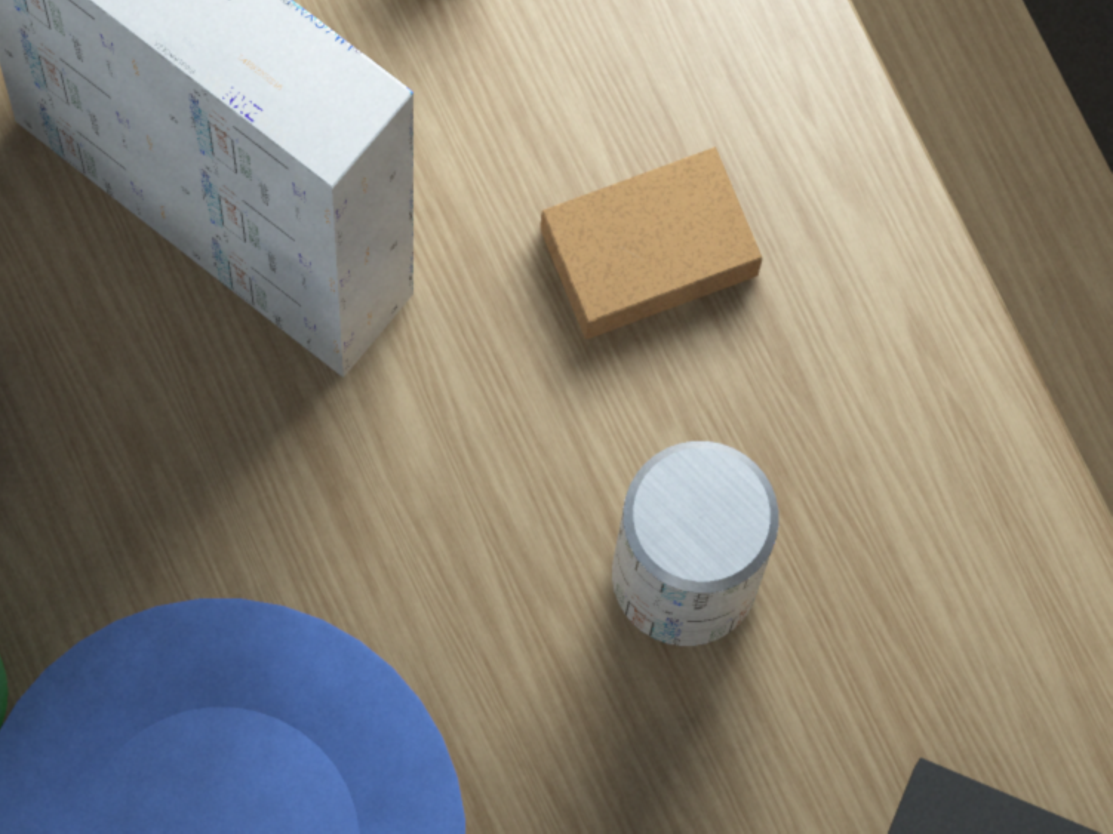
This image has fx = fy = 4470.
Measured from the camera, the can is 1.89 m away.
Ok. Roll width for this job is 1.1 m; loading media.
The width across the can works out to 0.06 m.
